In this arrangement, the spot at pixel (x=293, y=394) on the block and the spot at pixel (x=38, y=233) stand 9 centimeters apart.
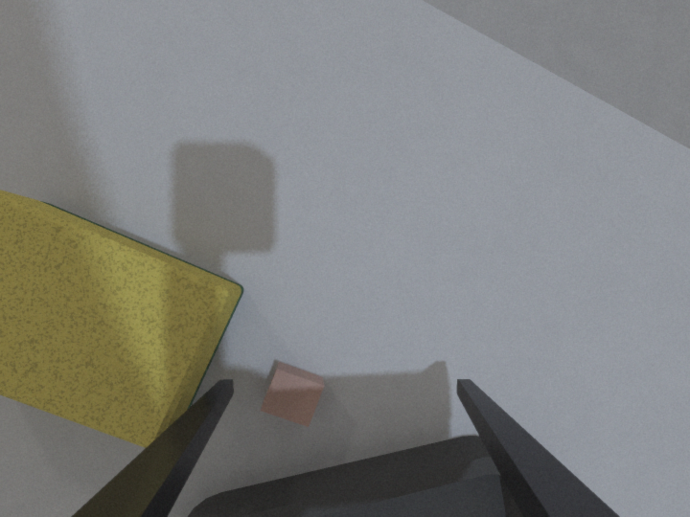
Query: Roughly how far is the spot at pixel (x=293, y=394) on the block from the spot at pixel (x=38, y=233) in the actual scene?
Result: 9 centimeters
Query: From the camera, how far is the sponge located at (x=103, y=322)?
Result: roughly 9.3 centimeters
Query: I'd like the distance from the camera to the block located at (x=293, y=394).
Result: roughly 11.7 centimeters
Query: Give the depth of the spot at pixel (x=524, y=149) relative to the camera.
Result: roughly 14.3 centimeters
